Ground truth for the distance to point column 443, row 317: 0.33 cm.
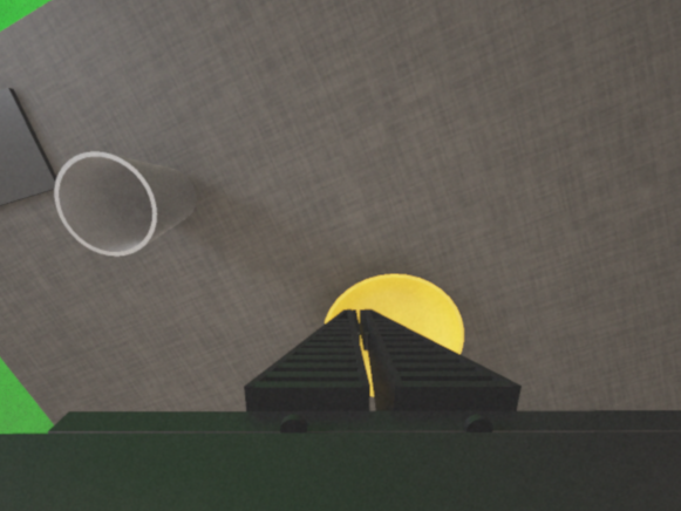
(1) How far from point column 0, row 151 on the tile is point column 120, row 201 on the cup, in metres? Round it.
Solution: 0.14 meters
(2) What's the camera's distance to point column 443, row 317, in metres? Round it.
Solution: That 0.33 cm doesn't fit this picture. I'd estimate 0.33 meters.
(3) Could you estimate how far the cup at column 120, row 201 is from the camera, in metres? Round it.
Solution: 0.28 meters
